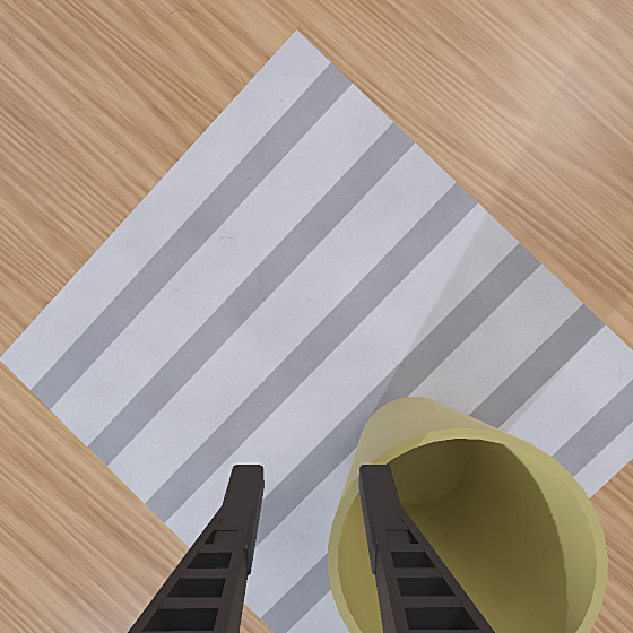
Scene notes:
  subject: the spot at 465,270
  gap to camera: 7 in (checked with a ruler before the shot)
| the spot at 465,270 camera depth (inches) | 7 |
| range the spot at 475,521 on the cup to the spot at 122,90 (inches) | 8.5 |
